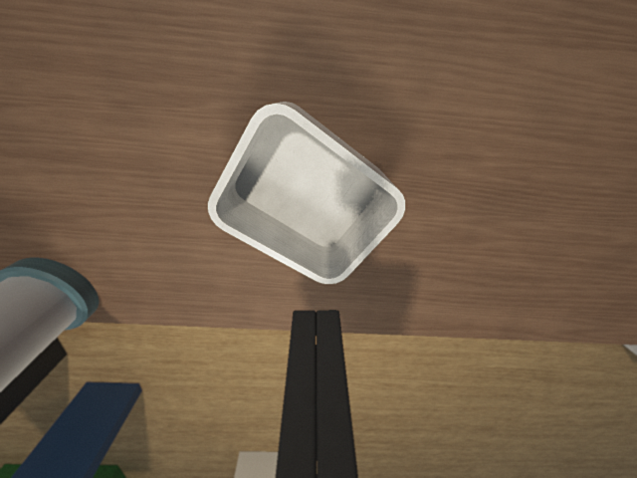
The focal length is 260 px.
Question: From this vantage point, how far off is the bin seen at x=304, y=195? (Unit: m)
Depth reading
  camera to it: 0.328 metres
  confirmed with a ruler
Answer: 0.328 metres

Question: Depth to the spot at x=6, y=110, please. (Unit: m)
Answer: 0.277 metres

